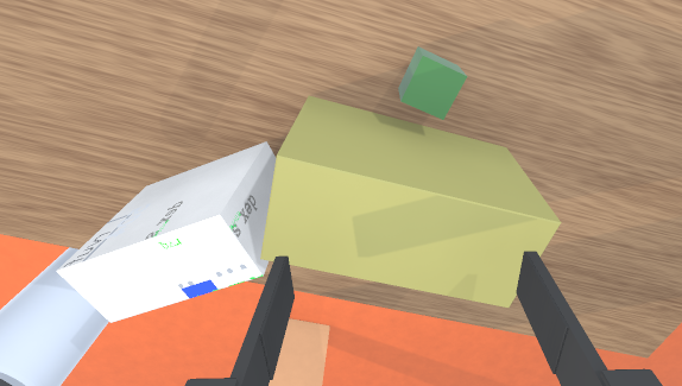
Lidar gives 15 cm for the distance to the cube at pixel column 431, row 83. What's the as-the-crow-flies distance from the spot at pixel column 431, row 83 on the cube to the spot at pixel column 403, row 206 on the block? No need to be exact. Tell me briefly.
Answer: Straight line: 6 cm.
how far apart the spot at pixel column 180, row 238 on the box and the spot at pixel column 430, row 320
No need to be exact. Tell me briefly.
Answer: Straight line: 121 cm.
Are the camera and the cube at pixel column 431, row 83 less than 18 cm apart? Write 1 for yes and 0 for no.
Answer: 1
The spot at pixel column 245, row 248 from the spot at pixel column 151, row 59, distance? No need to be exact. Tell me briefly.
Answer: Straight line: 10 cm.
